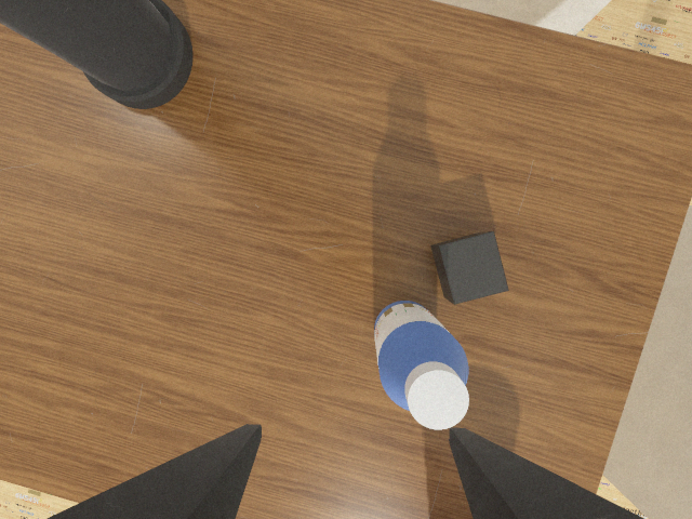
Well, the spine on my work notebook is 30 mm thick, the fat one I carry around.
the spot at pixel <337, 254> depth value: 318 mm
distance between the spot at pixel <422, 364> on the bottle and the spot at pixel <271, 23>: 301 mm
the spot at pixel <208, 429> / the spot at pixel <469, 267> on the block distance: 270 mm
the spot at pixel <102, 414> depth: 335 mm
